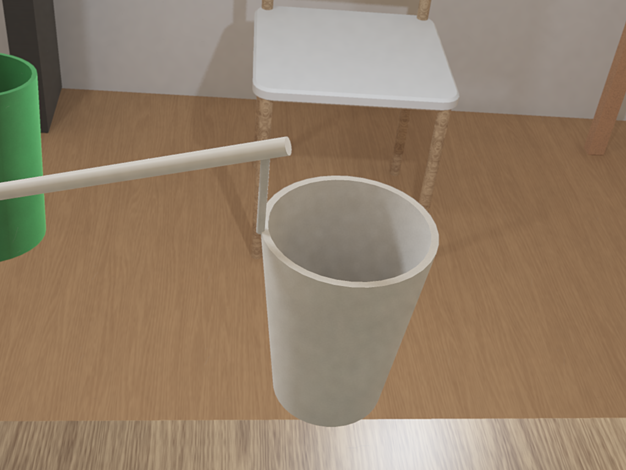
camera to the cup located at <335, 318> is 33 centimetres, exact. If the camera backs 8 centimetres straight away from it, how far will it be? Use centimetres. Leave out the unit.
41
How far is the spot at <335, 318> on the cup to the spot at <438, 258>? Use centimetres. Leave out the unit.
184
